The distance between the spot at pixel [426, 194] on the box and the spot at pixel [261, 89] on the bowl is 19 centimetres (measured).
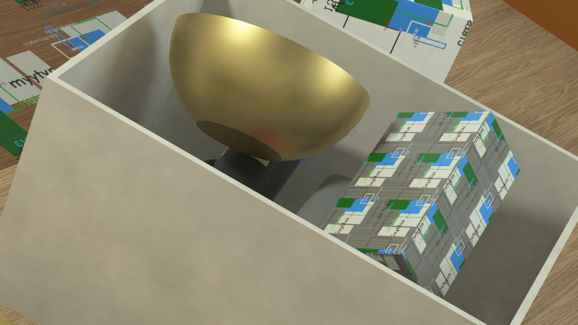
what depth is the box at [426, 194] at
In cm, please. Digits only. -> 155
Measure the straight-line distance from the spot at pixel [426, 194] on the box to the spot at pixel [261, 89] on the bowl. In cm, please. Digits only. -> 19
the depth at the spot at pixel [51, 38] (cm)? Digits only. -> 358
